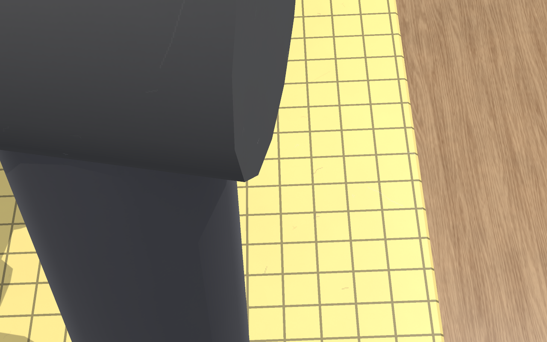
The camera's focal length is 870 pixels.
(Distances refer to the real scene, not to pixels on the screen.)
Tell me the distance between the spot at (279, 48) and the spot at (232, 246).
approx. 0.07 m
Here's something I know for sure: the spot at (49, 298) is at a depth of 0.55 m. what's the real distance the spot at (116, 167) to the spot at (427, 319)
approx. 0.37 m
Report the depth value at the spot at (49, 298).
0.55 m
